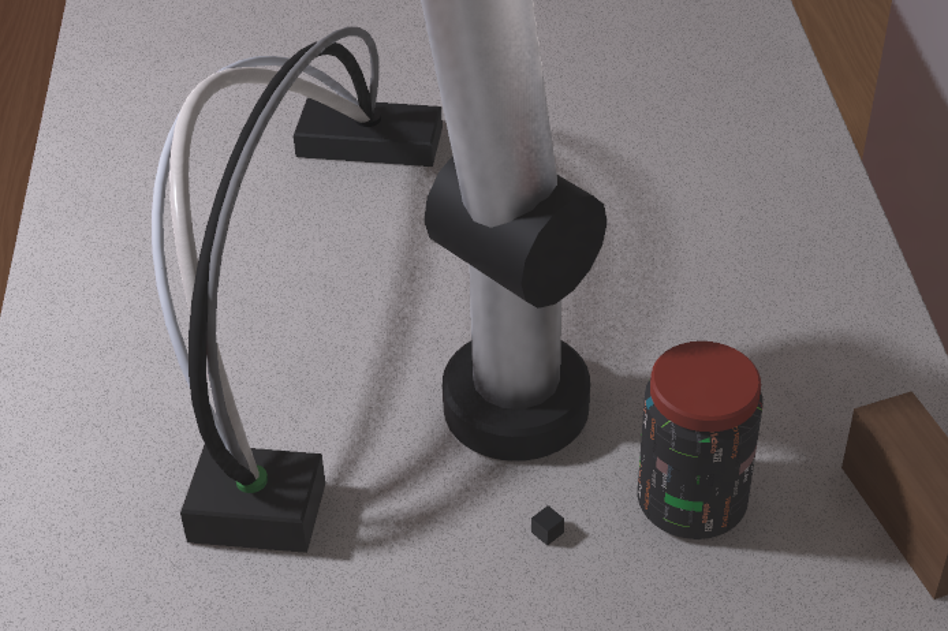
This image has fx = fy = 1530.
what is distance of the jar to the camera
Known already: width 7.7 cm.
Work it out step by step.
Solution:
True size ≈ 7.7 cm, as given
Endpoints: (642, 434), (756, 445)
Size in pixels = √((756 - 642)² + (445 - 434)²) = 115 px
Distance from the camera = focal length × true size / size in pixels = 1530 × 7.7 / 115 = 102.4 cm
